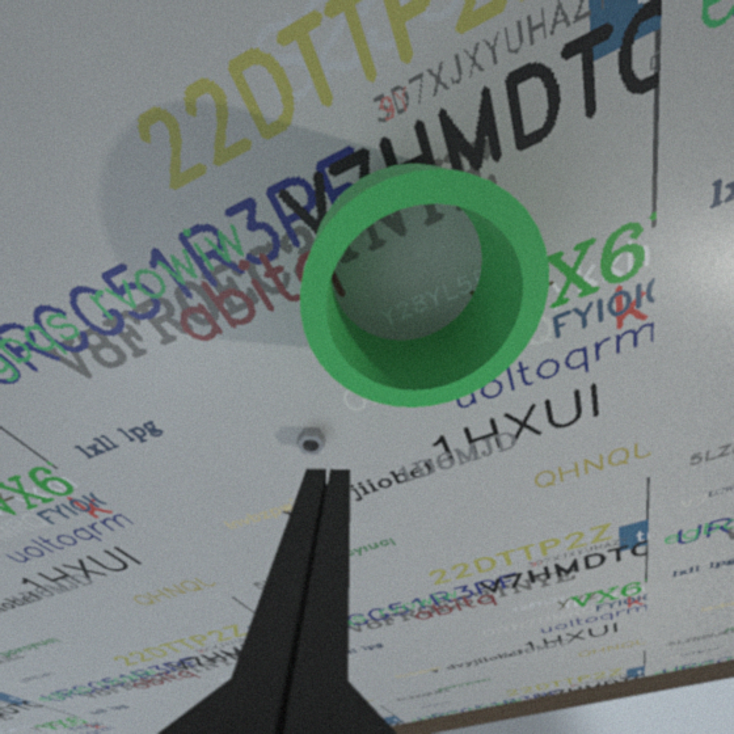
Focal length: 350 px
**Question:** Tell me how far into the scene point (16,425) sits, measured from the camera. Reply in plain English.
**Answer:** The camera depth at point (16,425) is 214 millimetres.

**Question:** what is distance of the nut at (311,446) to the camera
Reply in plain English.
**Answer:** The z-distance from the camera to the nut at (311,446) is 230 millimetres.

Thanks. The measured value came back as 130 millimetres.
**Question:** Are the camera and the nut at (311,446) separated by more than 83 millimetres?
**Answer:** yes

